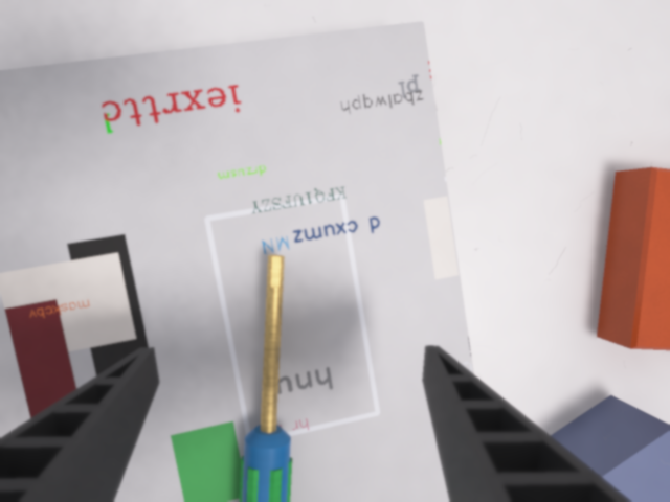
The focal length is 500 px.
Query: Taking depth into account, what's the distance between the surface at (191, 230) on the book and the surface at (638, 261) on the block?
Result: 170 mm
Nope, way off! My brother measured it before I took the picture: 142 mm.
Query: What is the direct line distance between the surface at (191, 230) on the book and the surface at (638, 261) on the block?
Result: 142 mm
